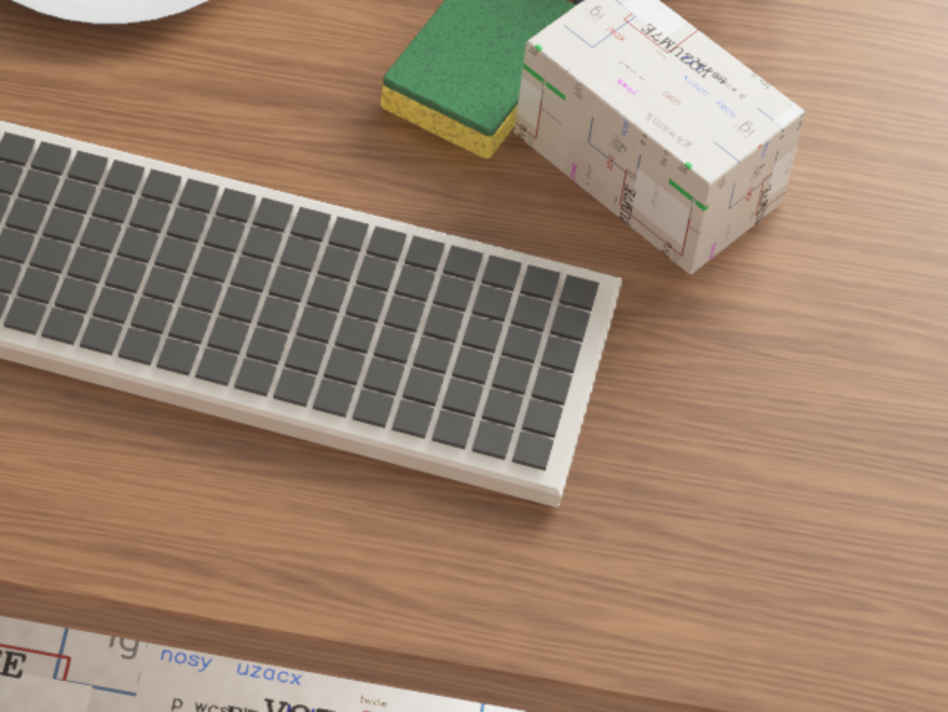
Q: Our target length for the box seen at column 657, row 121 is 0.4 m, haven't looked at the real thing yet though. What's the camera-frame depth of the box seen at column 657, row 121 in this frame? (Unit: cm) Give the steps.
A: Physical size ≈ 14.2 cm
Edge pixels: (544, 30), (770, 211)
Apparent size = √((770 - 544)² + (211 - 30)²) = 290 px
Focal length ≈ 3370 px
Distance = focal length × physical size / apparent size = 3370 × 14.2 / 290 = 165.0 cm
